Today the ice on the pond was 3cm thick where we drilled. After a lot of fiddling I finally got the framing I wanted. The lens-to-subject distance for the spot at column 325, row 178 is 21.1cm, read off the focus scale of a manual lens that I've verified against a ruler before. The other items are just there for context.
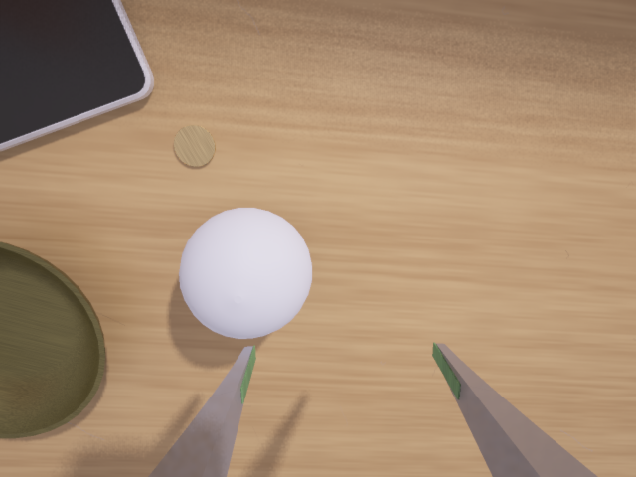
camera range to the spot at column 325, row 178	21.1cm
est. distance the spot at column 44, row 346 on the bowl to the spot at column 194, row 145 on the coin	15.7cm
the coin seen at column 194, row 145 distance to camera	20cm
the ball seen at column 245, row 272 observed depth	15.6cm
